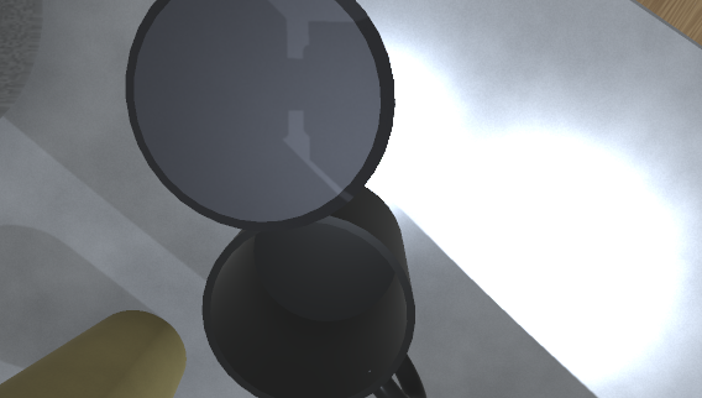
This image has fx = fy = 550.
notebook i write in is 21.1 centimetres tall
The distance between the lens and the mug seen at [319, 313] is 27.4 centimetres.
